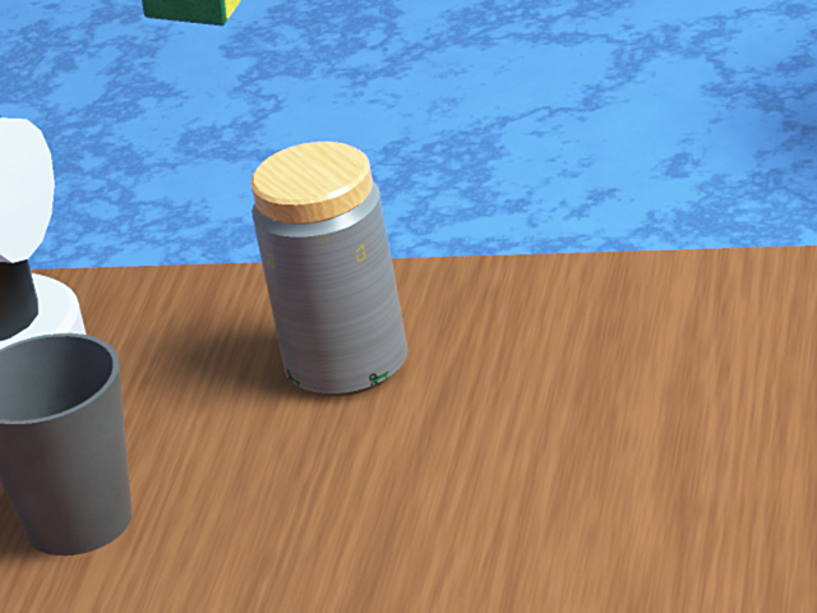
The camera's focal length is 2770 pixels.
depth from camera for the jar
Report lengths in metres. roughly 1.45 meters
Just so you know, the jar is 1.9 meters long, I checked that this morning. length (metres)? It looks closer to 0.14 meters, so I'd double-check that 1.9 meters.
